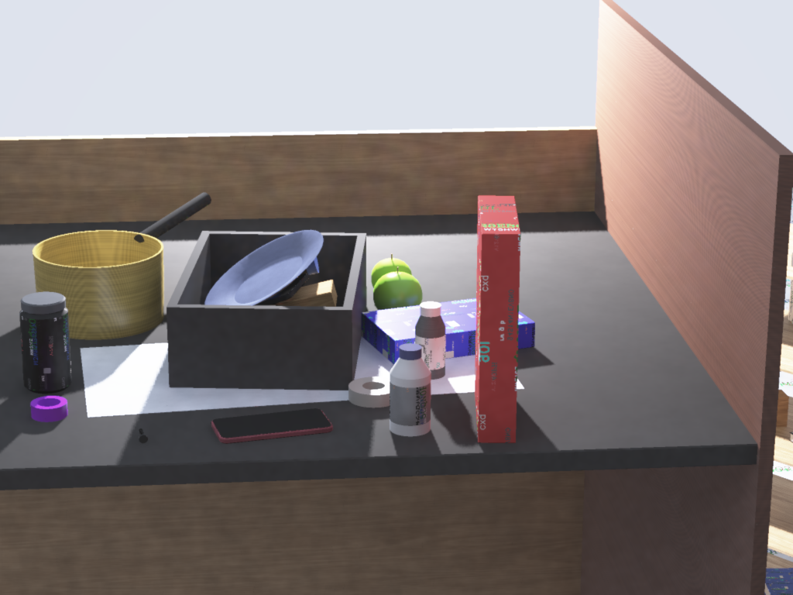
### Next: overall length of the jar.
0.5 feet

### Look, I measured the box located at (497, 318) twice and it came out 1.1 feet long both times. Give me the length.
1.1 feet

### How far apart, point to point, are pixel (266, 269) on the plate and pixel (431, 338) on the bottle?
0.9 feet

